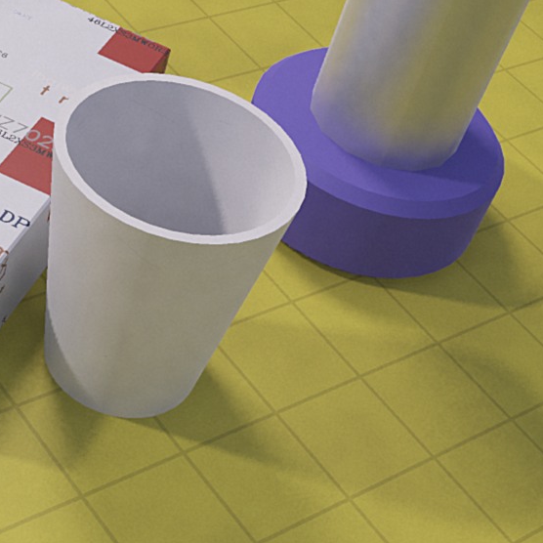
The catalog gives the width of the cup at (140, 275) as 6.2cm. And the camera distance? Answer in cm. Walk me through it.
Real span = 6.2 cm, as given
Edge pixels: (48, 241), (273, 251)
Span in pixels = √((273 − 48)² + (251 − 241)²) = 225 px
Focal length ≈ 1350 px
Distance = focal length × real span / span in pixels = 1350 × 6.2 / 225 = 37.2 cm
